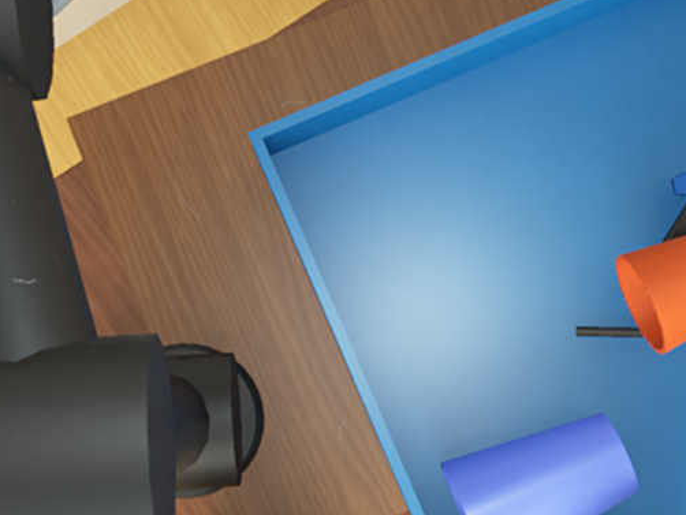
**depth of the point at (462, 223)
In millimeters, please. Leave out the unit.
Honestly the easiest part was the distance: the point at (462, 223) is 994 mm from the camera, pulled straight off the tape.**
994

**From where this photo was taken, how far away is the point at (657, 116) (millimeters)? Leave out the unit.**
1001

